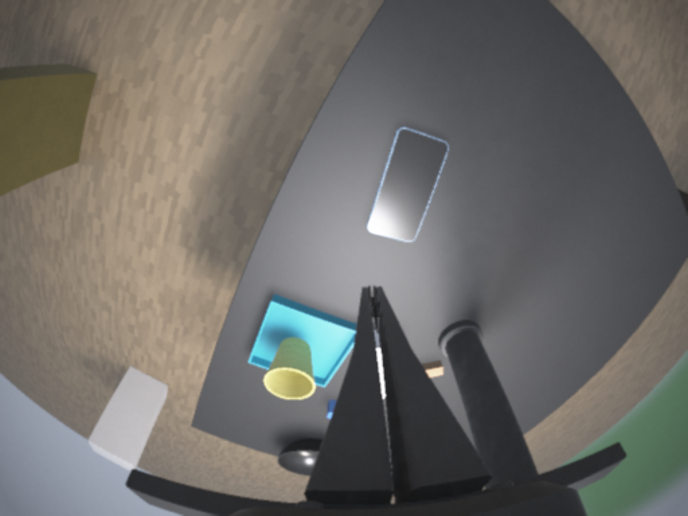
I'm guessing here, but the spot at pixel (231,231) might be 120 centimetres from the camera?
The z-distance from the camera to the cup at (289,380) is 53.2 centimetres.
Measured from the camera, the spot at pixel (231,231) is 121.2 centimetres away.
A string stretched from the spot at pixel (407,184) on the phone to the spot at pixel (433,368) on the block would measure 37.8 centimetres.
